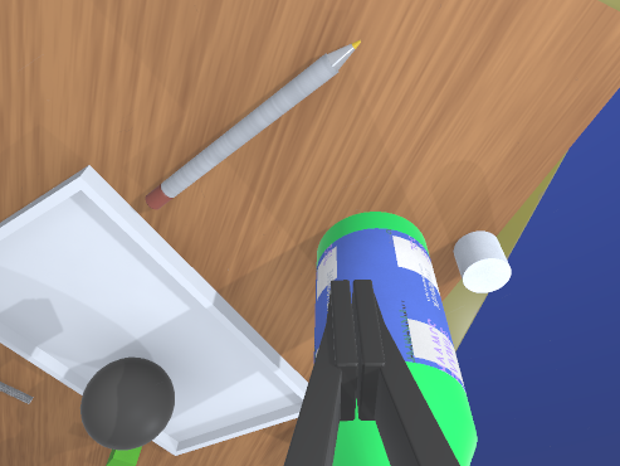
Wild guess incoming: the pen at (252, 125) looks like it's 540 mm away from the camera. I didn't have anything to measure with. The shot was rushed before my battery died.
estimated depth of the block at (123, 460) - 384 mm.
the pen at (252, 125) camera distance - 211 mm.
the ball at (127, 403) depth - 282 mm.
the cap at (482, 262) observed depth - 238 mm.
